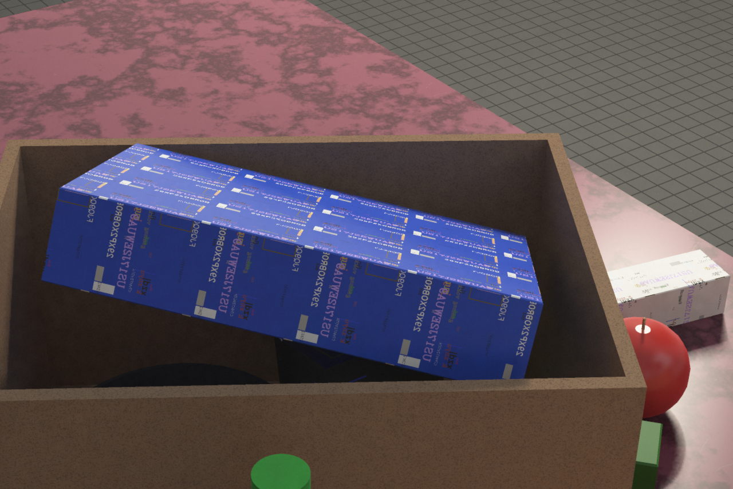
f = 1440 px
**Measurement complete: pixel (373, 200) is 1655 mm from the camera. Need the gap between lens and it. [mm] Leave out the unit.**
1655

